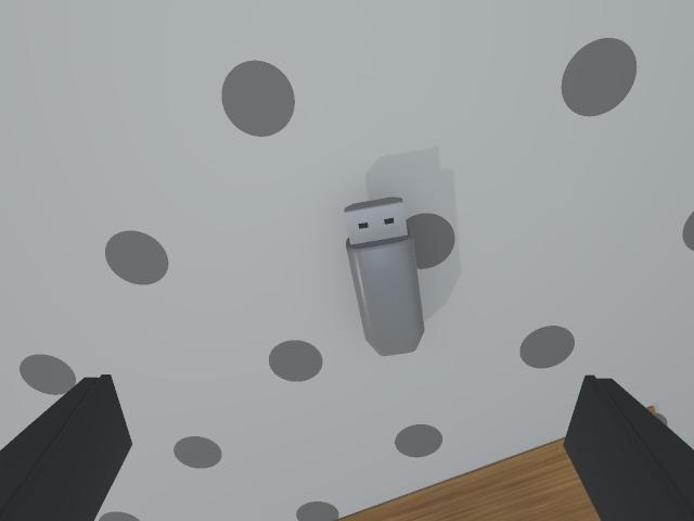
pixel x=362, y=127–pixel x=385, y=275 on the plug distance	0.035 m
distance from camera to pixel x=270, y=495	0.169 m
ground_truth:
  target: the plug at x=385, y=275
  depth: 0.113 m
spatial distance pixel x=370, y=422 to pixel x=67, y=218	0.107 m
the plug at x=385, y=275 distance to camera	0.113 m
